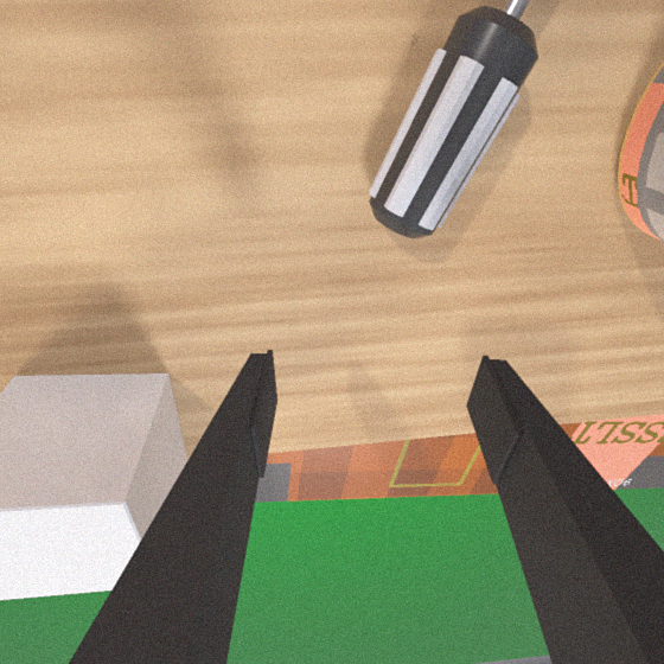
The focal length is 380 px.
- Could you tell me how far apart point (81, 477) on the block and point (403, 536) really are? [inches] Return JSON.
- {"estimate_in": 86}
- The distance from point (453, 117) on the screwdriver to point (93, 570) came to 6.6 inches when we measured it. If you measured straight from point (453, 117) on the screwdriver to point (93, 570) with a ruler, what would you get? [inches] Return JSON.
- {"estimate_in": 6.6}
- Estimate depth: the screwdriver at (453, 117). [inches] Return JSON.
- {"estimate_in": 3.4}
